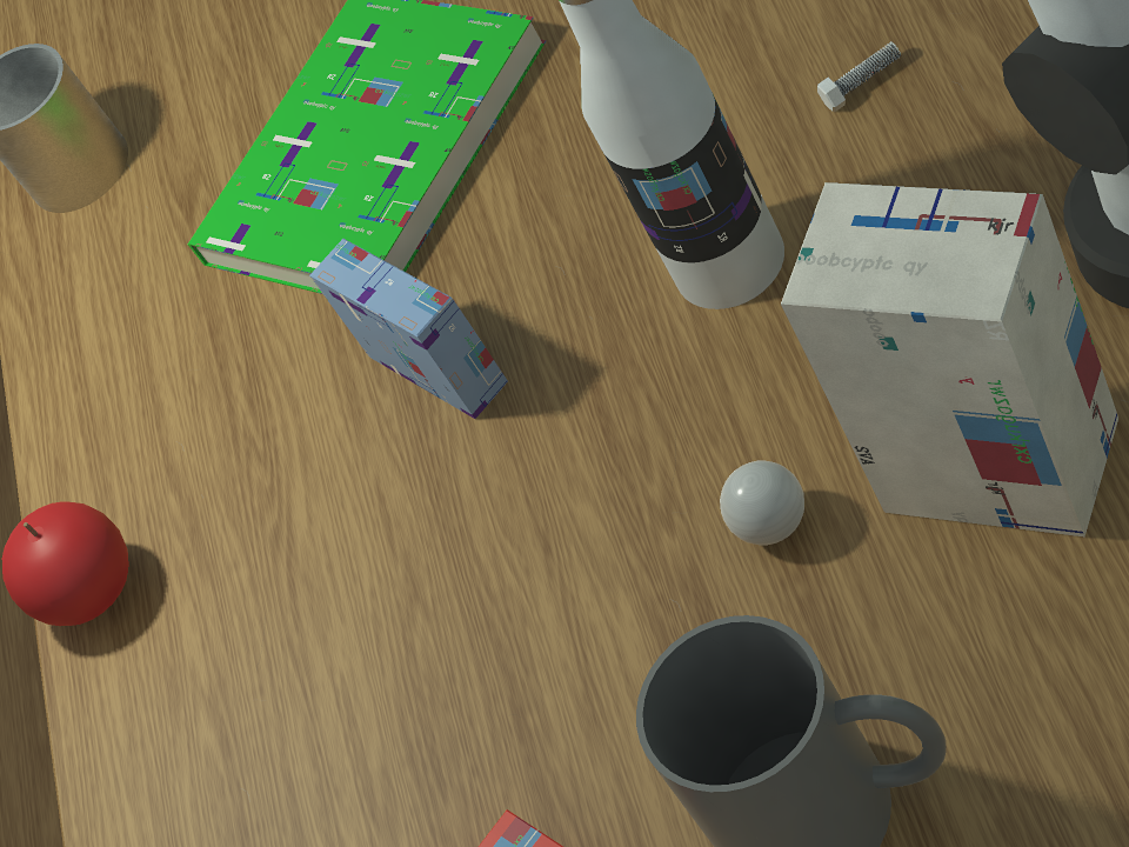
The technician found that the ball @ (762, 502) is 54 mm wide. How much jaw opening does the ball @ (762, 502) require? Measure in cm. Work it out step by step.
True size ≈ 5.4 cm (as stated)
No estimate is needed, so the answer is 5.4 cm.
